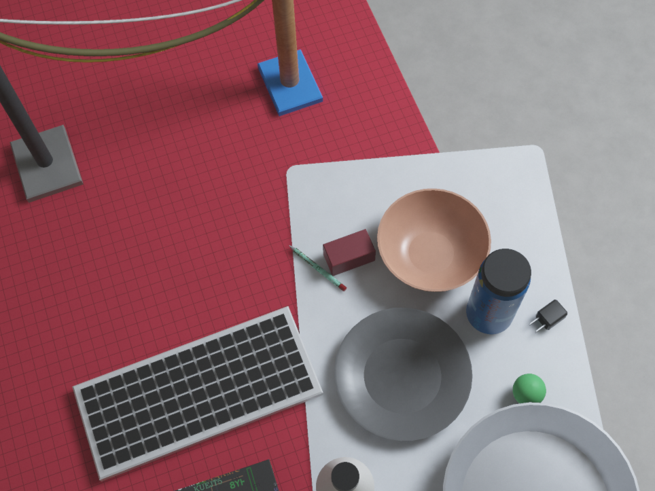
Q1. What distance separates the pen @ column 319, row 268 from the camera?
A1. About 128.9 cm.

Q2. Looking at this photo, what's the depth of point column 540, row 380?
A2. About 118.7 cm.

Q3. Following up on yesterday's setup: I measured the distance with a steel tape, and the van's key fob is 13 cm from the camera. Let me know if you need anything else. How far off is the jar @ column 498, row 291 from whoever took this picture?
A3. About 111.9 cm.

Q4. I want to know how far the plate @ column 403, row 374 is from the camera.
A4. About 122.7 cm.

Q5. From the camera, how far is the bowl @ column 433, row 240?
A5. About 130.8 cm.

